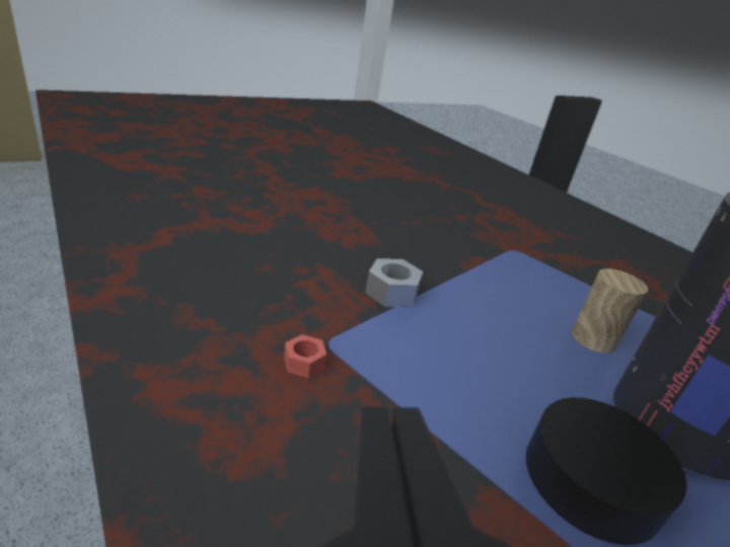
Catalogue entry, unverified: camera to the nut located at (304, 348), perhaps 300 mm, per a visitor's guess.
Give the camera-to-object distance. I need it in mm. The nut located at (304, 348) sits about 250 mm away.
